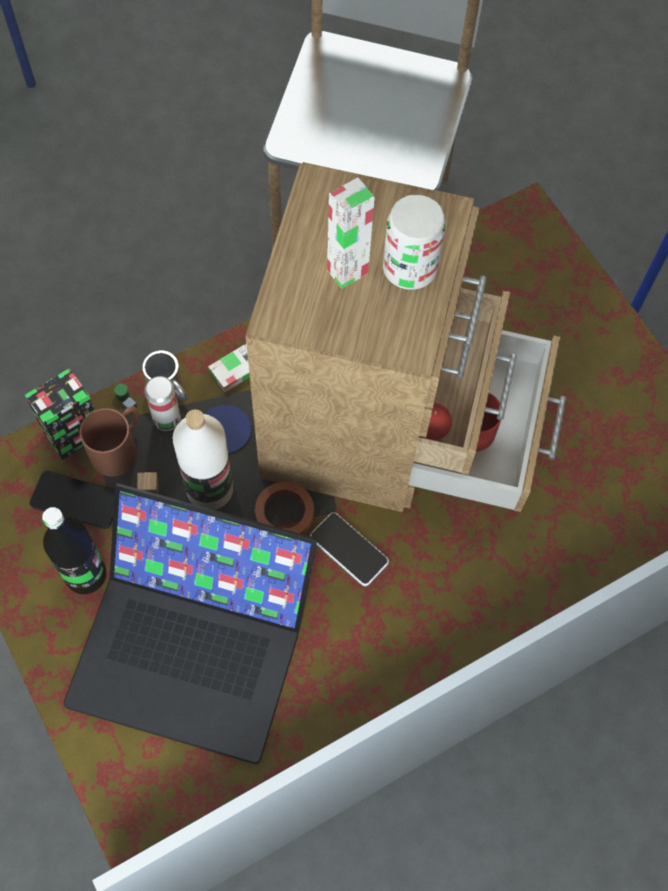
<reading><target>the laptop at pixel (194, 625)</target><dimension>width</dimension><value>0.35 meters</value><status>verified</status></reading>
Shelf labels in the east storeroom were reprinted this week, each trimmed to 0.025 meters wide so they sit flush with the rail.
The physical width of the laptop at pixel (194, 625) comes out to 0.35 meters.
